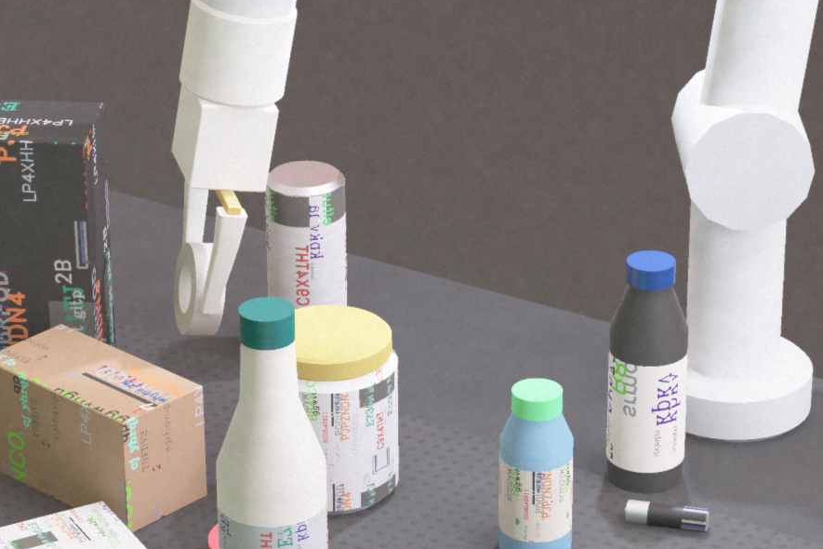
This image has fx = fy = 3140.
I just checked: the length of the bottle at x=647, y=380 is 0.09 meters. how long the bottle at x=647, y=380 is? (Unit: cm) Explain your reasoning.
Real span ≈ 9.0 cm (from the question)
There's nothing to calculate: the length is 9.0 cm.
